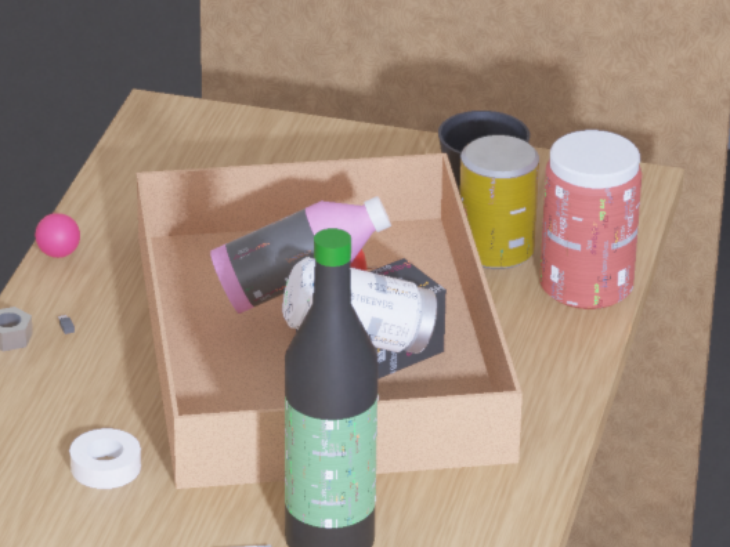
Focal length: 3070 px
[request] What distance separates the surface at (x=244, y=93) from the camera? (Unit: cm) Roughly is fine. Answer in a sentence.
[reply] Along the camera's viewing axis, the surface at (x=244, y=93) is 351 centimetres out.
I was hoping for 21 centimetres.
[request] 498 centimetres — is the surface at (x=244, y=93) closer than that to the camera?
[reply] Yes
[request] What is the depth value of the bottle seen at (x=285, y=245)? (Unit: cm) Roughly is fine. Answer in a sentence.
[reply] The camera is separated from the bottle seen at (x=285, y=245) by 277 centimetres.
